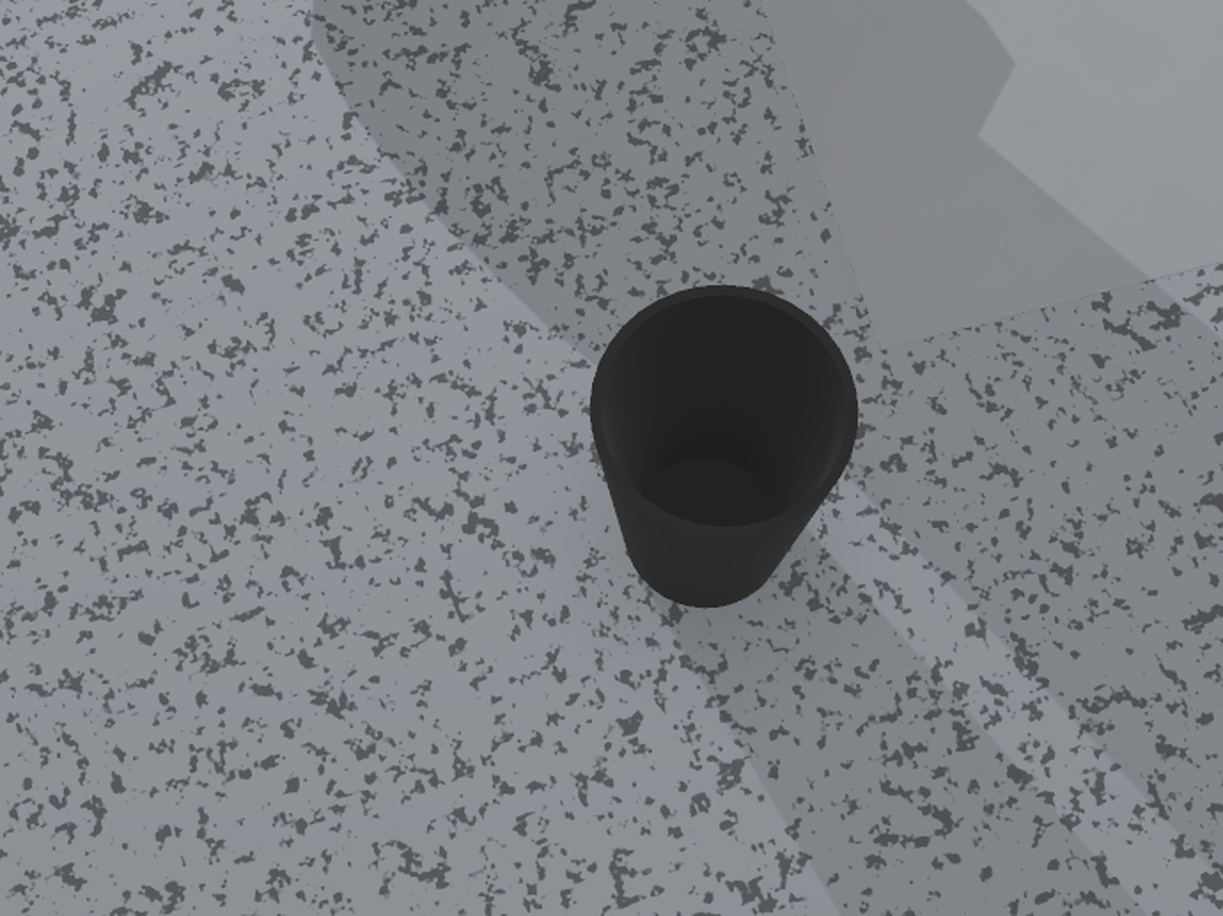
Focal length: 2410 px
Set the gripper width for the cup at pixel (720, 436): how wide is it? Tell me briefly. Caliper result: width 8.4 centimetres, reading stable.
8.4 centimetres
